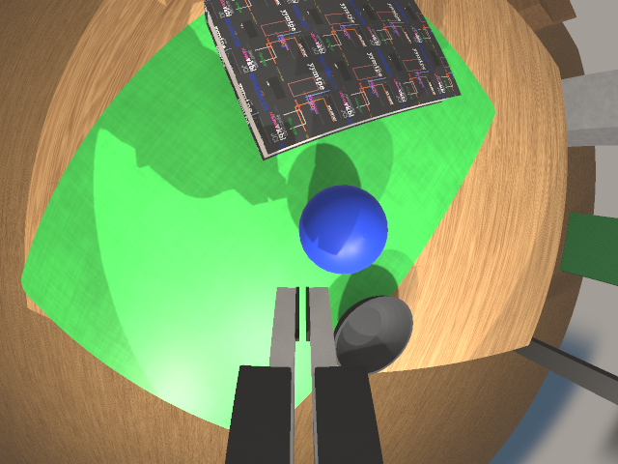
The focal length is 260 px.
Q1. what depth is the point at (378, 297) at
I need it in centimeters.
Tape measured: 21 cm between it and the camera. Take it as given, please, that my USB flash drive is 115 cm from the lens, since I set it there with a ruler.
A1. 21 cm

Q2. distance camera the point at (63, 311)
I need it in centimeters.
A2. 15.6 cm

